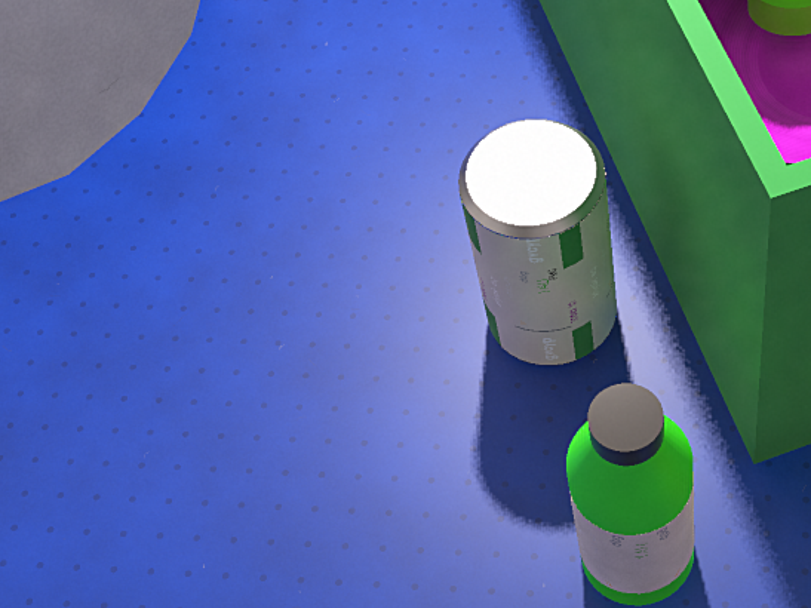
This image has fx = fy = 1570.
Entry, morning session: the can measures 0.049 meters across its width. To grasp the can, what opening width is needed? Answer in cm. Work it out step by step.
Physical span = 4.9 cm (as stated)
So the width is 4.9 cm.
